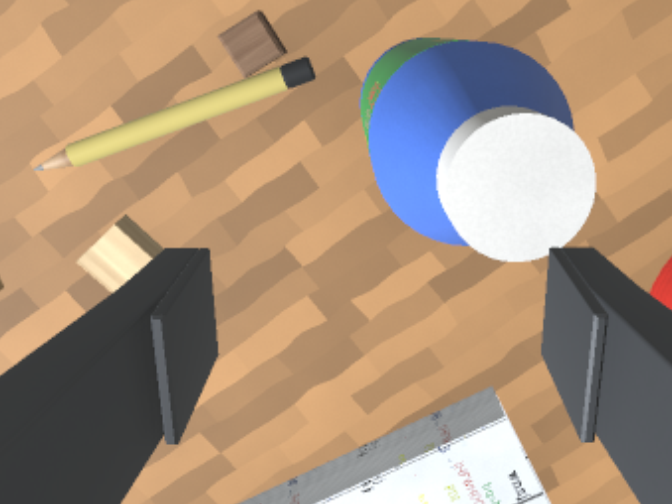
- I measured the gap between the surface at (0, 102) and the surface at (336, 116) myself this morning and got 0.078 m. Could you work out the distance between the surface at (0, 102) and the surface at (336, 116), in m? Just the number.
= 0.078
